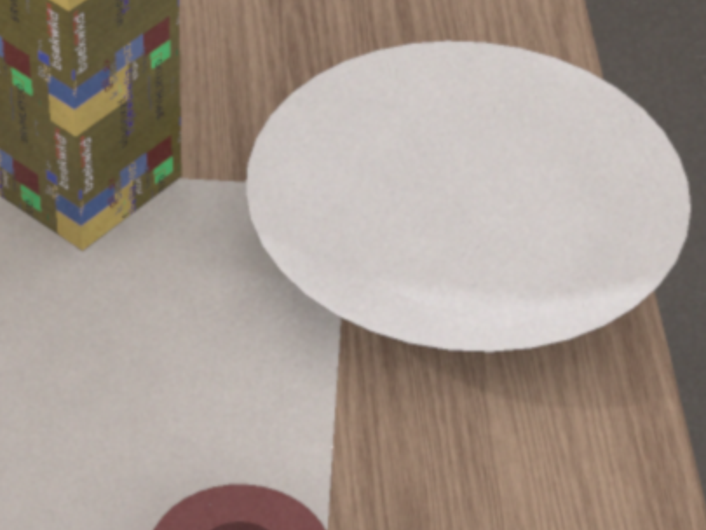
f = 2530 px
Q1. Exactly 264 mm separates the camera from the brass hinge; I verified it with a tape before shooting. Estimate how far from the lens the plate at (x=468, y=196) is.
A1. ~1059 mm

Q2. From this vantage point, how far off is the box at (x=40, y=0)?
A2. ~949 mm

